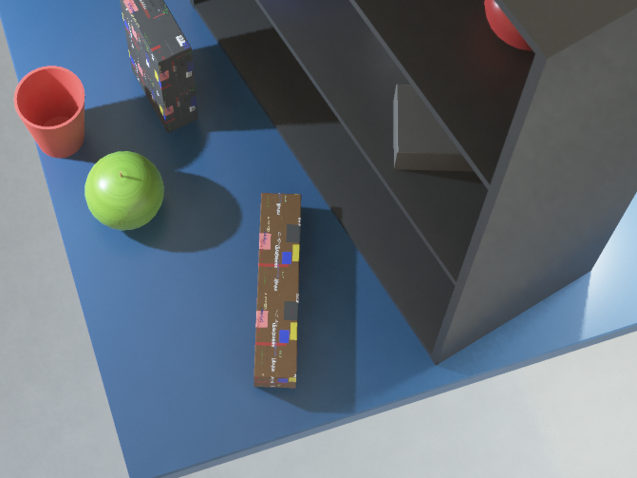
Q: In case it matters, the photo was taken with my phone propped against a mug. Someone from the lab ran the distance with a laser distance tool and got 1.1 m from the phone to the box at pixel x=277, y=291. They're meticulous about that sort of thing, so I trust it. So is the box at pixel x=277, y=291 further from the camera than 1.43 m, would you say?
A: no
